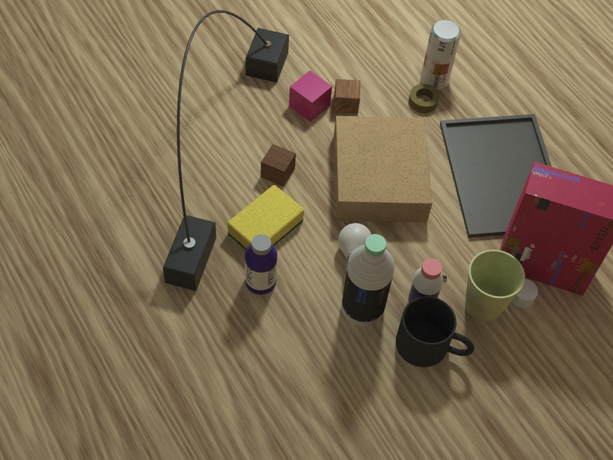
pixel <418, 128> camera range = 1.71 m.
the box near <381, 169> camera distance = 1.65 m.
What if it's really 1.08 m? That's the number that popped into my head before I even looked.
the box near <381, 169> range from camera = 1.65 m.
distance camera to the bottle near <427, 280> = 1.49 m.
